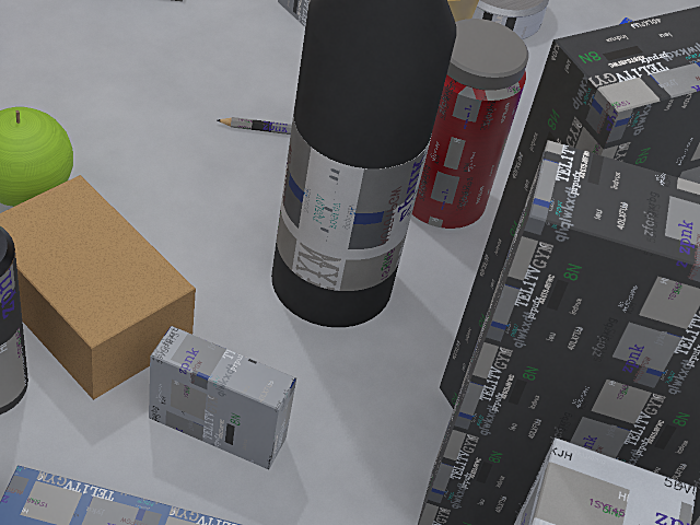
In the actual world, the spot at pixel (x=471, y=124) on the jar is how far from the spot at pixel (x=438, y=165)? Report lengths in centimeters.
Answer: About 4.9 cm apart.
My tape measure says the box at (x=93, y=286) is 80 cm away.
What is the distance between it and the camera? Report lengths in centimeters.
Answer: The camera is 80 cm from the box at (x=93, y=286).
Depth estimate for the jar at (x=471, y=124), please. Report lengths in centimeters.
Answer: The camera is 87.2 cm from the jar at (x=471, y=124).
